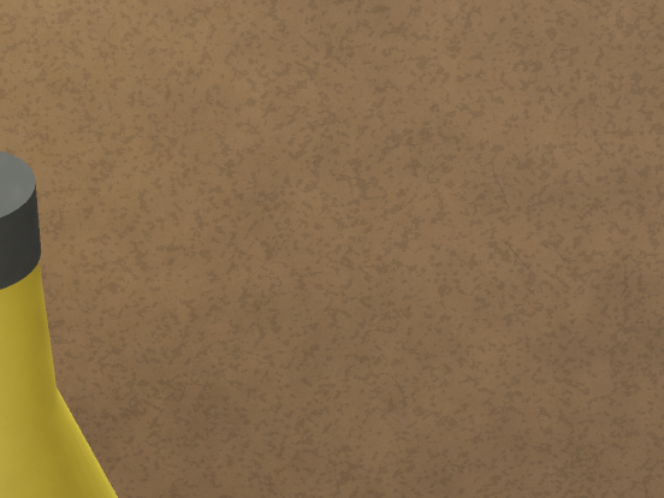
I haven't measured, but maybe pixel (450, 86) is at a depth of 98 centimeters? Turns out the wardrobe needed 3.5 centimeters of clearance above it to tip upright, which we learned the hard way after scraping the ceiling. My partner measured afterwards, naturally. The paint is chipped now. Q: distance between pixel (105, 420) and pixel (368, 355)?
7 centimeters
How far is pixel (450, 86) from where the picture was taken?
89.2 centimeters
